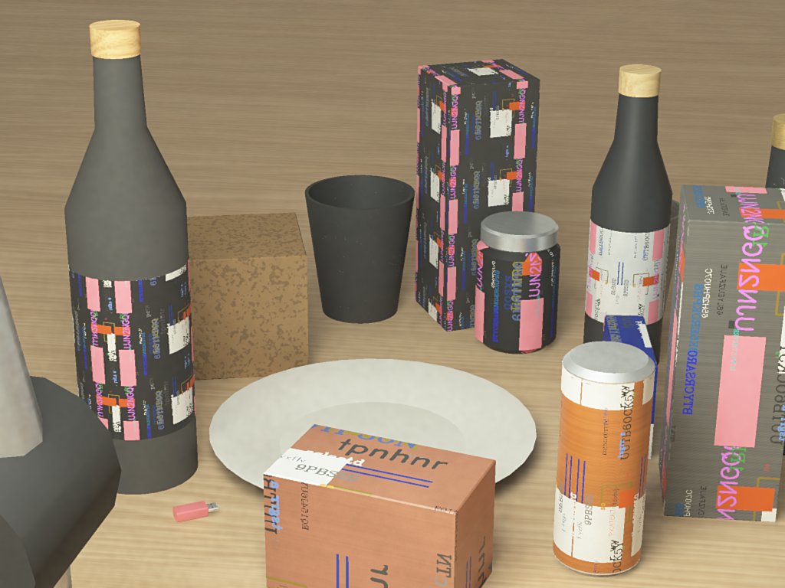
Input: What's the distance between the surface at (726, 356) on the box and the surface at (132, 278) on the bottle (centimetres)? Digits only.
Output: 36.7
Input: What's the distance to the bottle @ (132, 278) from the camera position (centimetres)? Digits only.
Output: 96.3
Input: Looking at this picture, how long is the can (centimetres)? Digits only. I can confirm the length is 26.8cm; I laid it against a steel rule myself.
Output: 26.8
